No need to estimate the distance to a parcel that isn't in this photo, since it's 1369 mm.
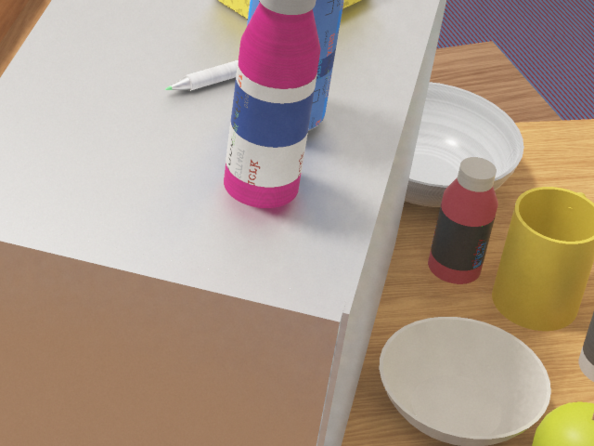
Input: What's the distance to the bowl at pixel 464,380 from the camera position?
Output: ~1292 mm.
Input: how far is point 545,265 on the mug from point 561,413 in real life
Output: ~156 mm.
